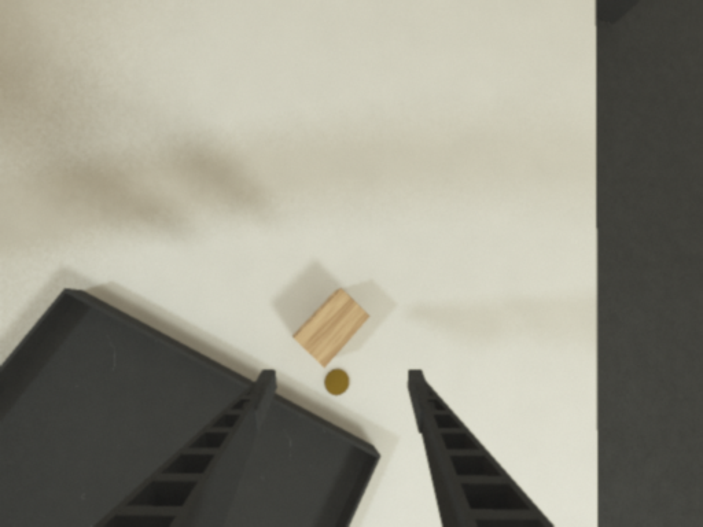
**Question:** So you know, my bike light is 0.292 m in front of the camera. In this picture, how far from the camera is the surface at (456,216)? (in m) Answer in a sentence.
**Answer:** Along the camera's viewing axis, the surface at (456,216) is 0.327 m out.

